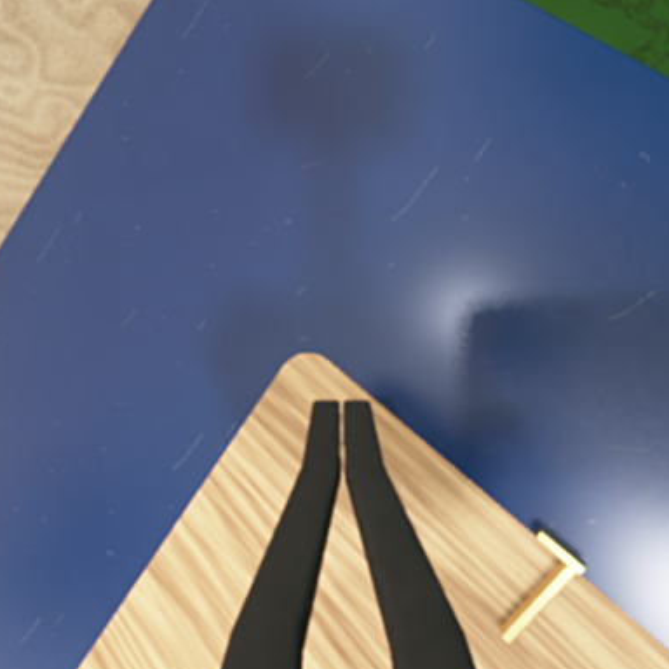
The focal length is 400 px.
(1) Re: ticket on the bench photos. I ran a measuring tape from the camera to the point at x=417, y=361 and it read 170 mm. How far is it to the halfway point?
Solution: Going by the figure you gave, it's 85 mm.
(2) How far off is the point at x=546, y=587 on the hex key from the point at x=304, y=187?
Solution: I get 186 mm.
